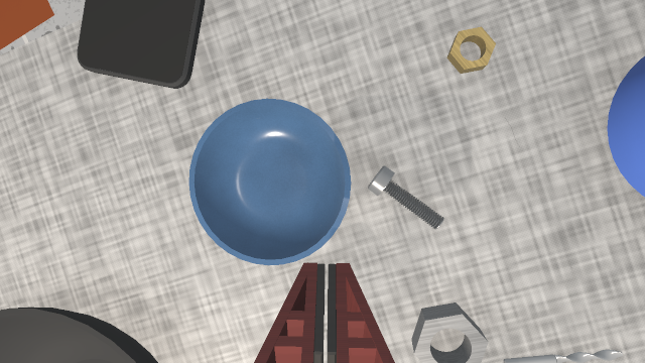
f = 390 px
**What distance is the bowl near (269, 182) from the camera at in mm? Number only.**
220

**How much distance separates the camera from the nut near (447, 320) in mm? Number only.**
196

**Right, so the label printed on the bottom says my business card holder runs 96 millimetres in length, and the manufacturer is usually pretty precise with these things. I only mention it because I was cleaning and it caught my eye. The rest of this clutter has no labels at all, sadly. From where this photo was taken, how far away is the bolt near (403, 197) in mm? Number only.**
203

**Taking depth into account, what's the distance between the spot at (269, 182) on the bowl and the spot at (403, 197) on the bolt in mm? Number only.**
74

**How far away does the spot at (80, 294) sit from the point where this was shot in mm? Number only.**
245

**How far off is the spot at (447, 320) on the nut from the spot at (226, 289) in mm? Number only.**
125

